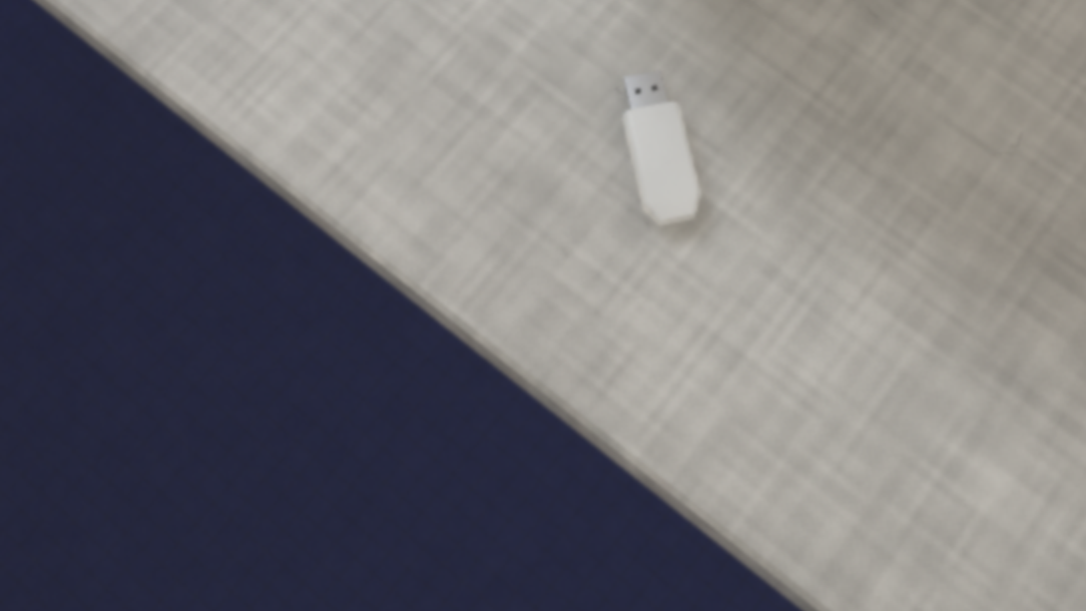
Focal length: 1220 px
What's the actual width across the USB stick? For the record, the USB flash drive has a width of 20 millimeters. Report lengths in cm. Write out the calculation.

Depth ≈ 37.1 cm
Opposite edges: (632, 154), (689, 140)
Span in the image = √((689 - 632)² + (154 - 140)²) = 59 px
Real span = depth × span in the image / focal length = 37.1 × 59 / 1220 = 1.8 cm
